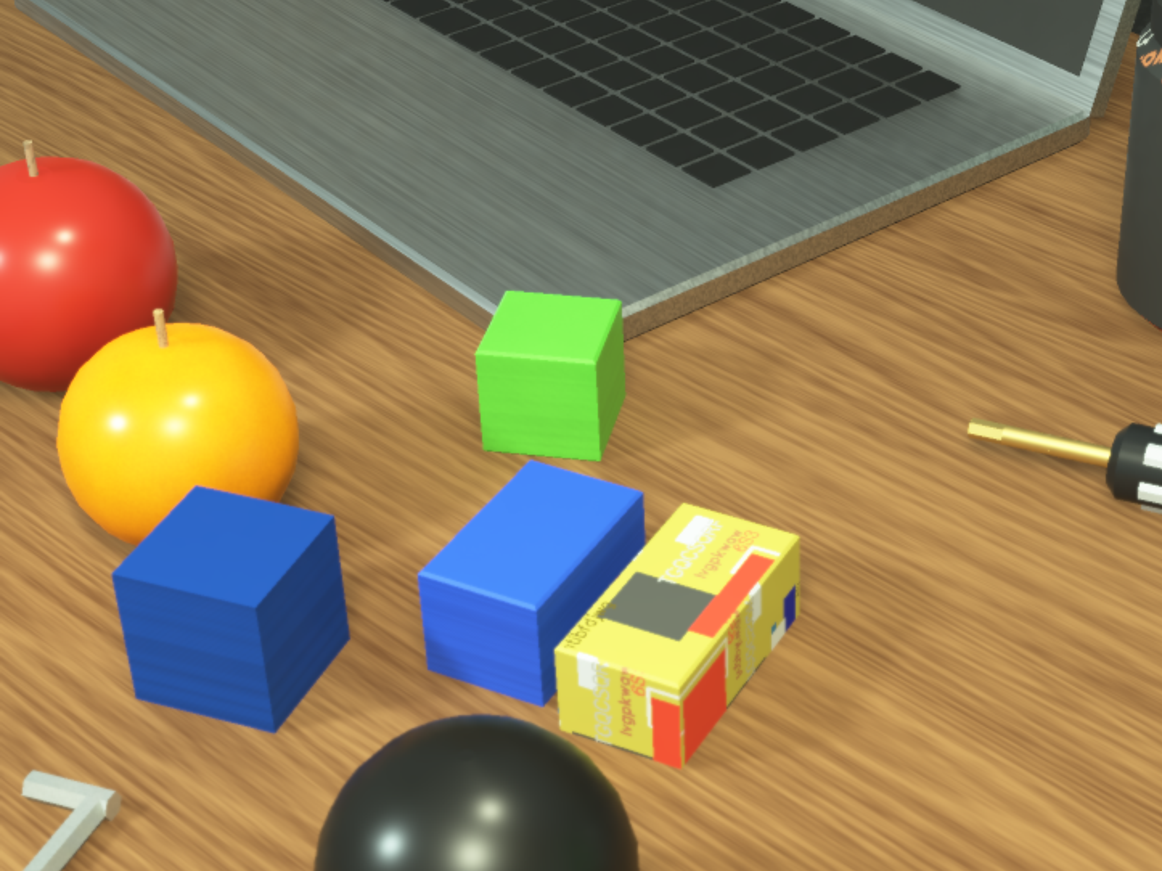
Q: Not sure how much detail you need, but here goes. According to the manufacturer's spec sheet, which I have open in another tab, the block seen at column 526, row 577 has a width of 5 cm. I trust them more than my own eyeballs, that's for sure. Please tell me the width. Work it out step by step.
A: Real size = 5.0 cm (as stated)
No estimate is needed, so the answer is 5.0 cm.
